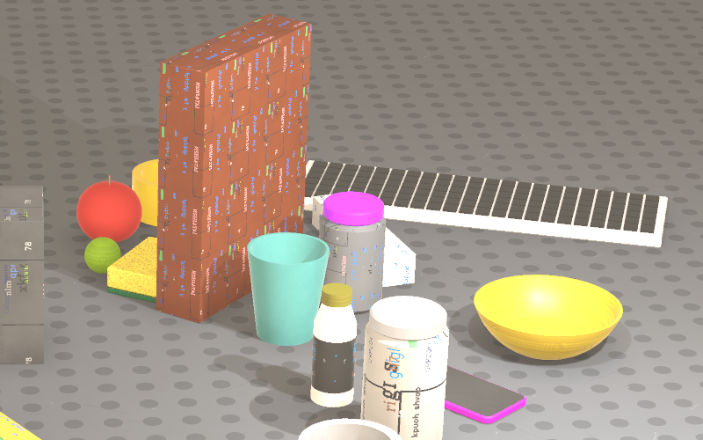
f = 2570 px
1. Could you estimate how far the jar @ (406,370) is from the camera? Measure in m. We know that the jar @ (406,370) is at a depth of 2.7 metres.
2.7
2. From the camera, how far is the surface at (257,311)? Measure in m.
2.99
